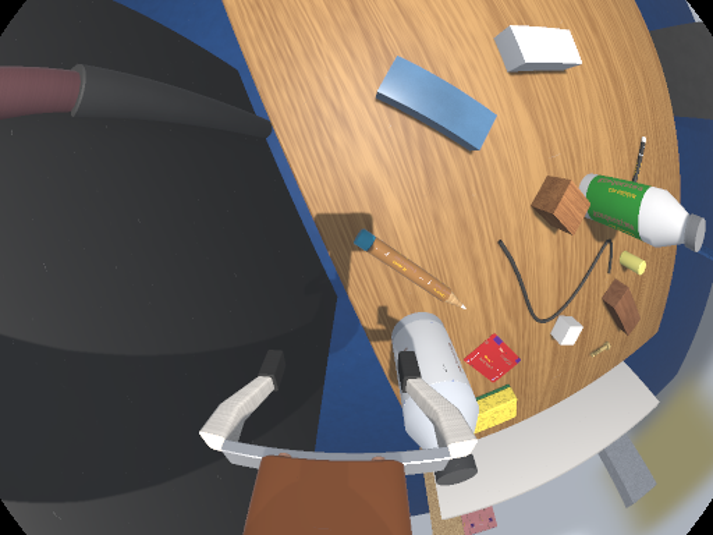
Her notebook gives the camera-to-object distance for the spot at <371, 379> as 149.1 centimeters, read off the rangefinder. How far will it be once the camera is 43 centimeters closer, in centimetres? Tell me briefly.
That comes to 106.1 centimeters.
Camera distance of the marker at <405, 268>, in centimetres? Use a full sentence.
The camera is separated from the marker at <405, 268> by 25.1 centimeters.
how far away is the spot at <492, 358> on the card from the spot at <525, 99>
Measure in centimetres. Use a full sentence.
The 3D distance between the spot at <492, 358> on the card and the spot at <525, 99> comes to 32.4 centimeters.
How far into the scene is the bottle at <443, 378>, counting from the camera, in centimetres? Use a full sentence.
Seen from the camera, the bottle at <443, 378> lies at a depth of 19.4 centimeters.
